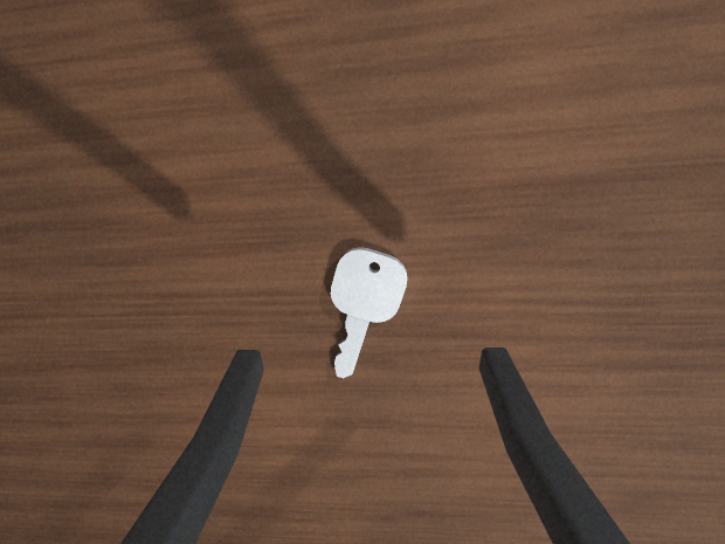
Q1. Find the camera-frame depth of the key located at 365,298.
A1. ~14.5 cm

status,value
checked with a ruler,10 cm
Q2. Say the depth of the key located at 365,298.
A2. 10 cm

